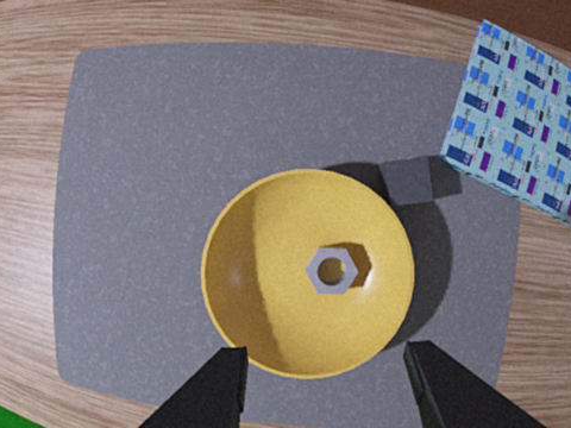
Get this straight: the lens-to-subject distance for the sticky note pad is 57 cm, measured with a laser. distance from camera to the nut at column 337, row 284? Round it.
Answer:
approx. 32 cm
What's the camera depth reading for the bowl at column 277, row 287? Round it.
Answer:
approx. 34 cm
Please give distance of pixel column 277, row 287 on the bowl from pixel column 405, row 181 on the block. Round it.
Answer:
approx. 14 cm
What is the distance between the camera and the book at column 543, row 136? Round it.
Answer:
approx. 31 cm
